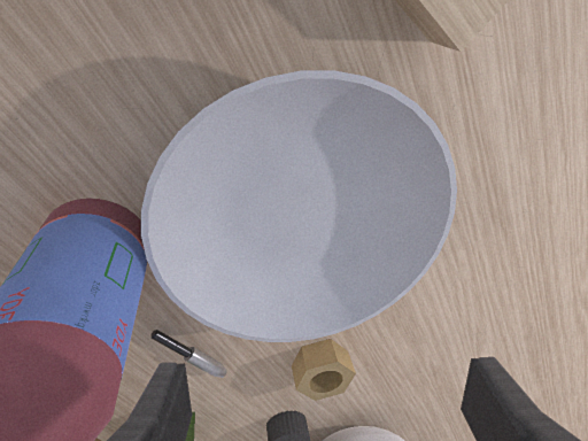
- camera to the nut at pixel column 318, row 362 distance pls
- About 0.267 m.
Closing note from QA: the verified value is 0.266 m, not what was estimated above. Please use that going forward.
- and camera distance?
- 0.266 m.
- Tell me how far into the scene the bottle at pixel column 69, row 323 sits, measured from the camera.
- About 0.129 m.
